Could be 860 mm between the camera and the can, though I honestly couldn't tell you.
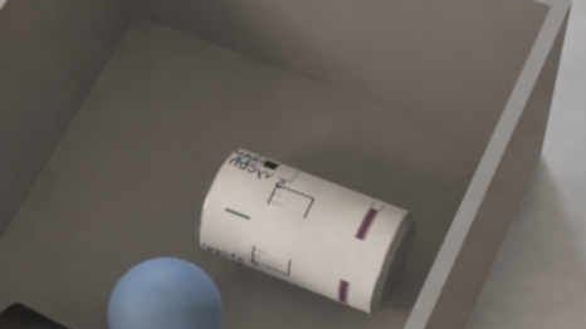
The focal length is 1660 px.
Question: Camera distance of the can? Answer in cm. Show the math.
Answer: Real span ≈ 12.9 cm
Edges: (203, 192), (403, 267)
Span in pixels = √((403 - 203)² + (267 - 192)²) = 214 px
Distance = focal length · real span / span in pixels = 1660 · 12.9 / 214 = 100.1 cm
